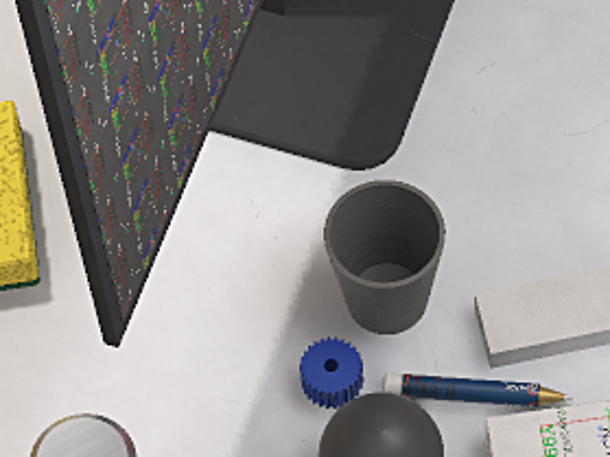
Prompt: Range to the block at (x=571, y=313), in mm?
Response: 1465mm

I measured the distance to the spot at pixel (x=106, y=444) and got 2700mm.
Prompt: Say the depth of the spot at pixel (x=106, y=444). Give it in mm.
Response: 2700mm

